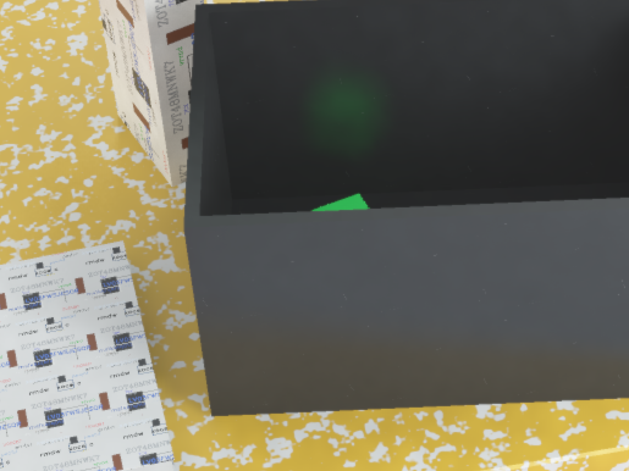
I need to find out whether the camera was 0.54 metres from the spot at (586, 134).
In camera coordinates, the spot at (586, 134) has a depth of 1.5 metres.
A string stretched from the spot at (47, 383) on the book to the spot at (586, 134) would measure 0.4 metres.
